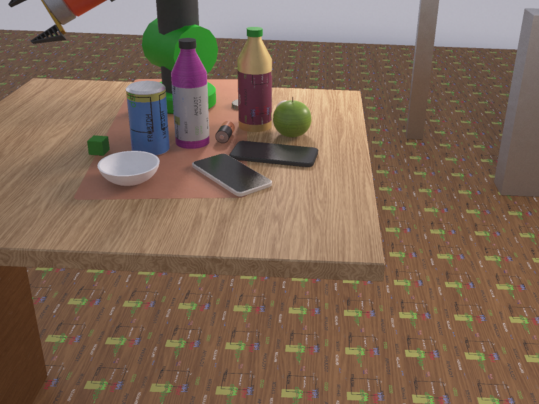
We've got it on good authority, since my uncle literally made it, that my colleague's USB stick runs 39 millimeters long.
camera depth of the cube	1101 millimeters
